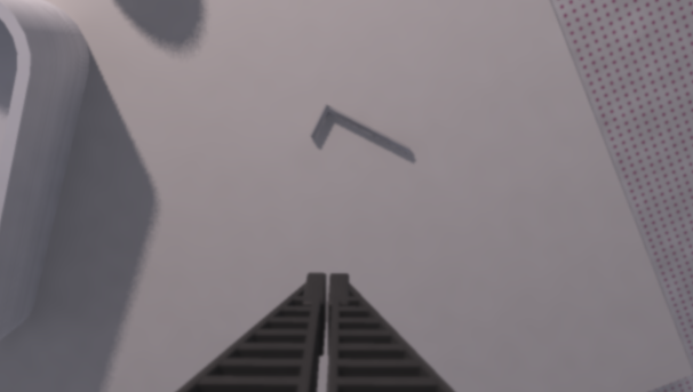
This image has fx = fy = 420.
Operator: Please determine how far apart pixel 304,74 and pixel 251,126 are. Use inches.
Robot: 1.5 inches
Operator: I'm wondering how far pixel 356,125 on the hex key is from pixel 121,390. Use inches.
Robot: 8.5 inches
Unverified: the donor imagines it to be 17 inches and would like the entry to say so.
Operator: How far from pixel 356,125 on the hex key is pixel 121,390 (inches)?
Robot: 8.5 inches
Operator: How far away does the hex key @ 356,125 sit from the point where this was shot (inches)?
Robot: 8.1 inches
